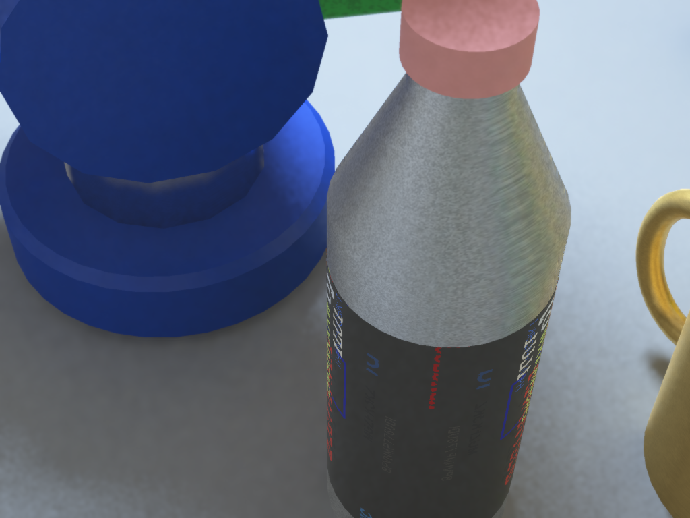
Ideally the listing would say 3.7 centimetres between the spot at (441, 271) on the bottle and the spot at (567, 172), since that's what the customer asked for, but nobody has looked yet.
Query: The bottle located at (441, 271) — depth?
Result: about 27.7 centimetres
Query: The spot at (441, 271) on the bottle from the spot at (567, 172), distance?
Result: about 24.5 centimetres
